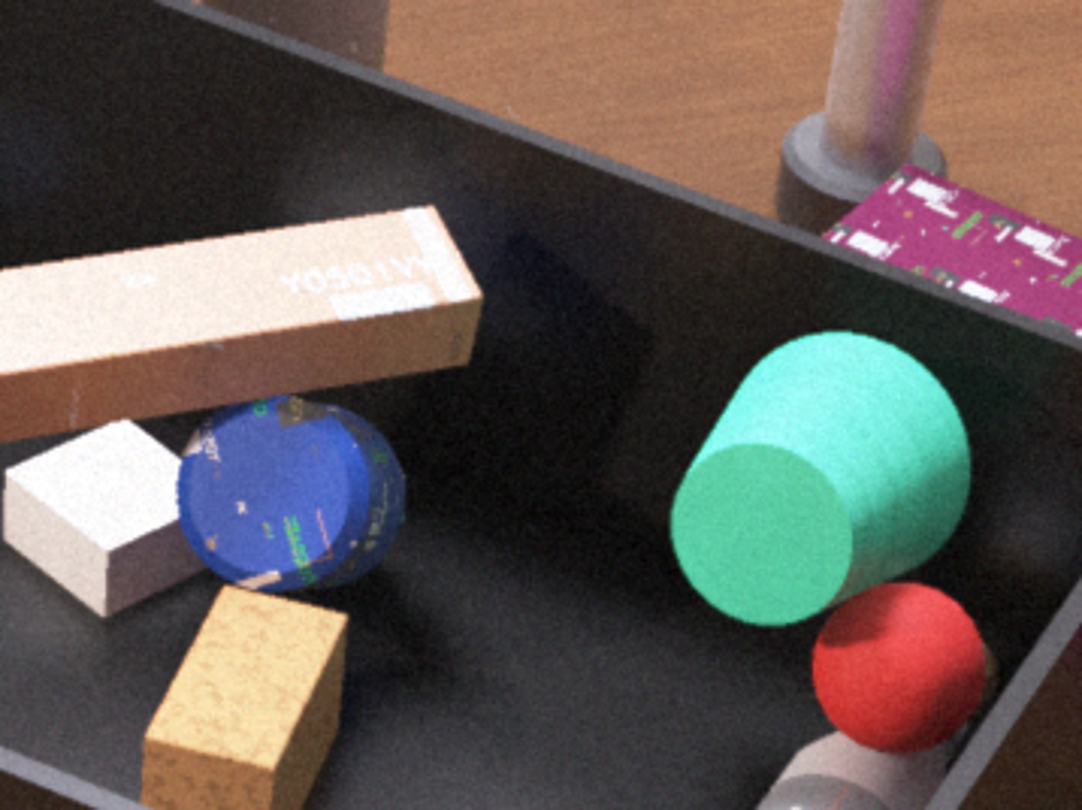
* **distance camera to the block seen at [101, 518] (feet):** 5.2
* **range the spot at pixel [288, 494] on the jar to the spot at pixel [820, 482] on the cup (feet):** 0.7
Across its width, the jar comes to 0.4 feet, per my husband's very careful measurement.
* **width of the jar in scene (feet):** 0.4
